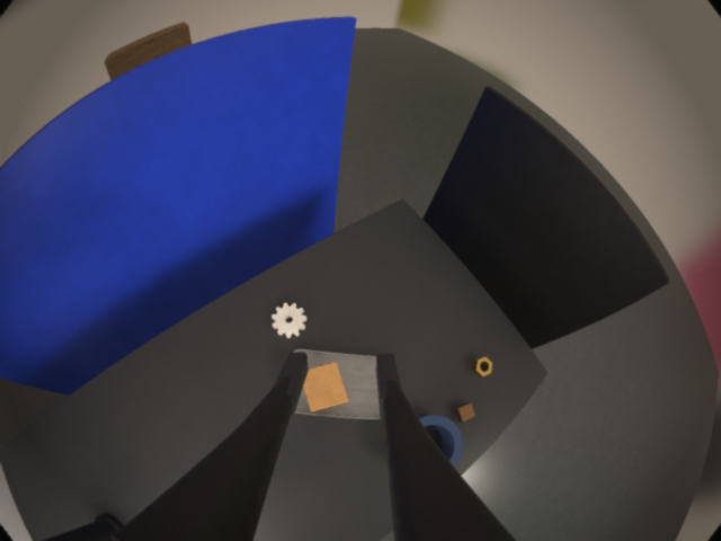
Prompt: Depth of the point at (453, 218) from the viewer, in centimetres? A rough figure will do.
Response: 73

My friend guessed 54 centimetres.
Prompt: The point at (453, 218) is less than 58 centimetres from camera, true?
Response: No.

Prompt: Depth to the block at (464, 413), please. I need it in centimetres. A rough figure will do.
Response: 40

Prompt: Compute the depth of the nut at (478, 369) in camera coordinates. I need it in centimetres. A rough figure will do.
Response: 43

